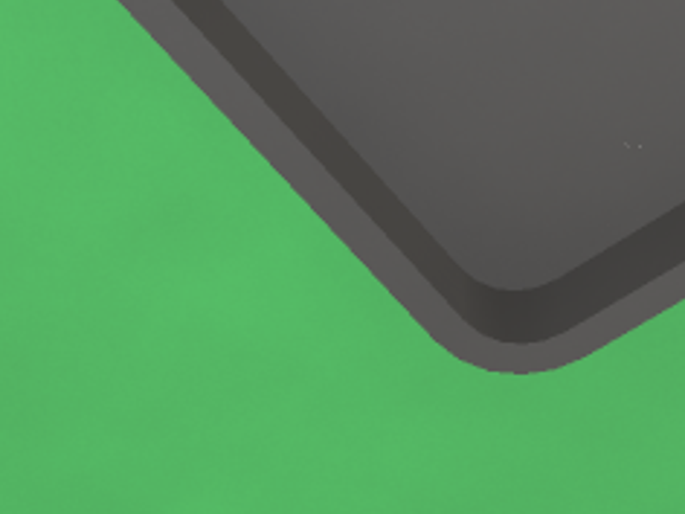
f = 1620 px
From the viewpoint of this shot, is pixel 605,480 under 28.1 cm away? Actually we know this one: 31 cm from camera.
nope
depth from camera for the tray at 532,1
25.2 cm
